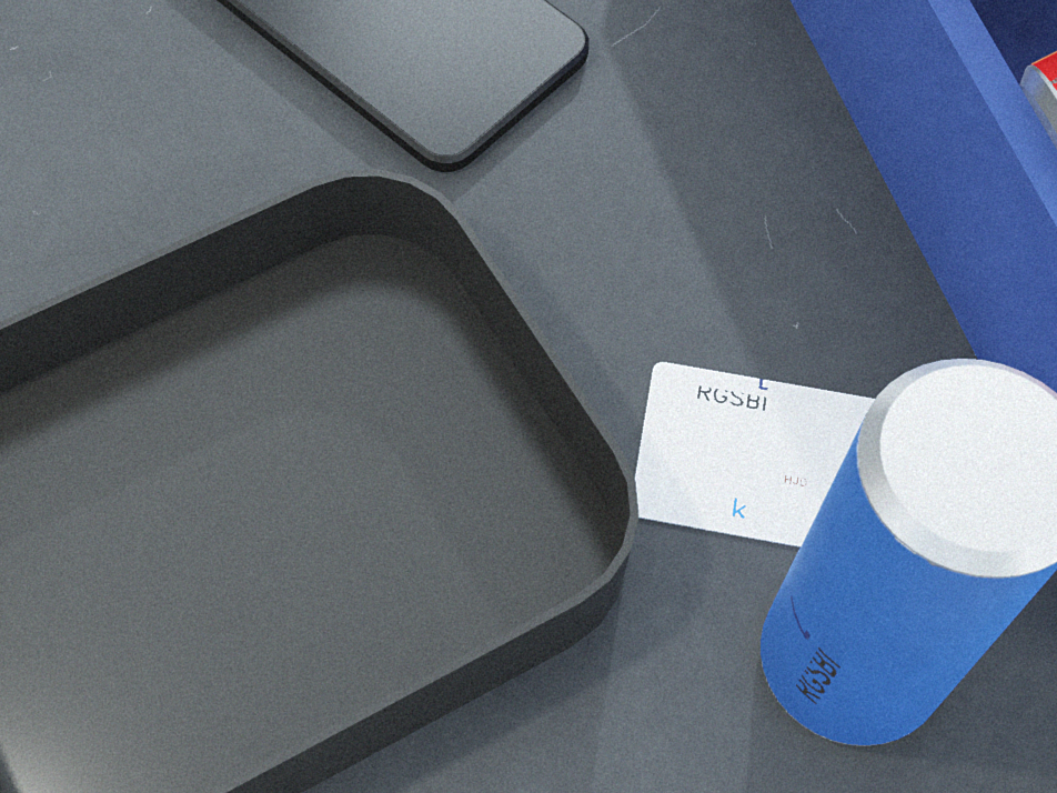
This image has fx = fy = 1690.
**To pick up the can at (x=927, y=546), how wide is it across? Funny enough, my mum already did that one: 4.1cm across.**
4.1cm.

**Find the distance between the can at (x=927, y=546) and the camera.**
27.9cm.

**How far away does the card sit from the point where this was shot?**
40cm.

